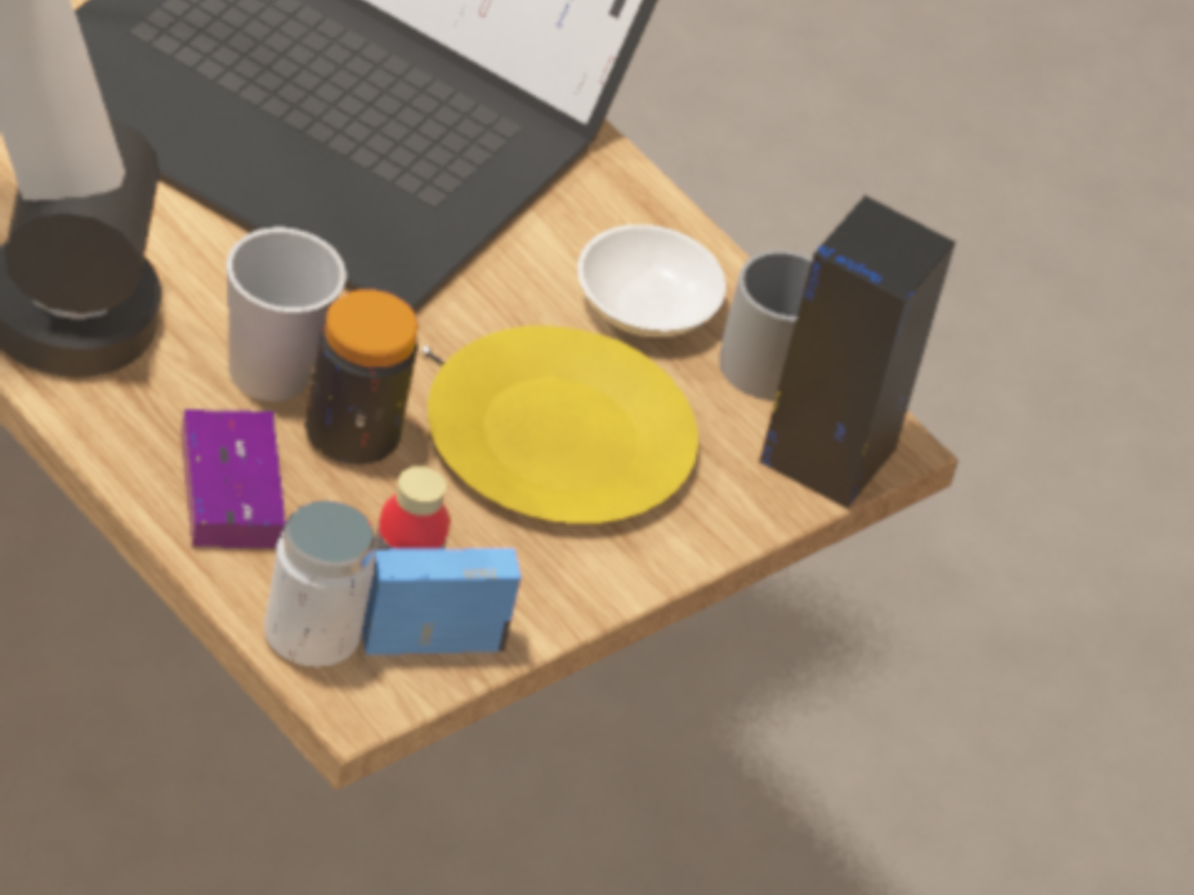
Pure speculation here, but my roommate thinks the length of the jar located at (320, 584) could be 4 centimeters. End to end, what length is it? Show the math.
Distance from the camera ≈ 345.2 cm
Opposite edges: (306, 664), (335, 503)
Size in the image = √((335 - 306)² + (664 - 503)²) = 164 px
Focal length ≈ 5440 px
Actual size = distance from the camera · size in the image / focal length = 345.2 · 164 / 5440 = 10.4 cm
